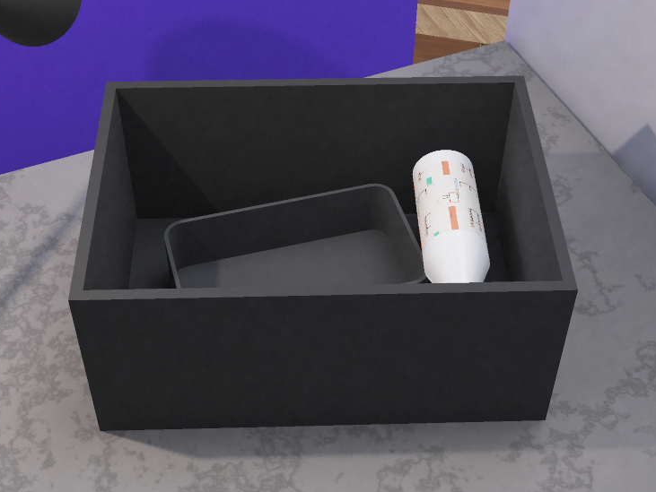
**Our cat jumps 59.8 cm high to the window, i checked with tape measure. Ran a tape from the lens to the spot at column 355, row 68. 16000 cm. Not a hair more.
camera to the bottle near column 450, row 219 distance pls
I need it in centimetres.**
96.9 cm

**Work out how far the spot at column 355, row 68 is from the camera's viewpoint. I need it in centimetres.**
About 160.3 cm, going by the photo. Is 16000 cm a typo?

